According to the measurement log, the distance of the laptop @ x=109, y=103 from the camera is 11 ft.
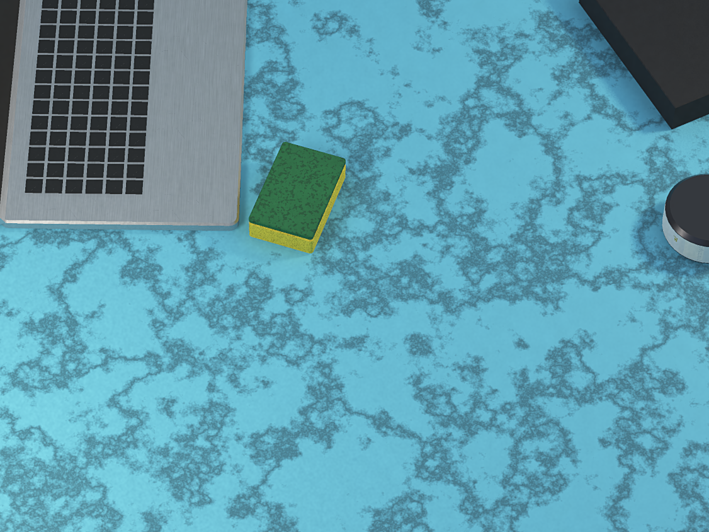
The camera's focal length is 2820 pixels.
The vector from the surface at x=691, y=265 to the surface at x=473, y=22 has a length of 1.4 ft.
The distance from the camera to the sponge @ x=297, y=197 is 10.7 ft.
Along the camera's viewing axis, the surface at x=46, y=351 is 10.4 ft out.
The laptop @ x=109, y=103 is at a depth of 11 ft.
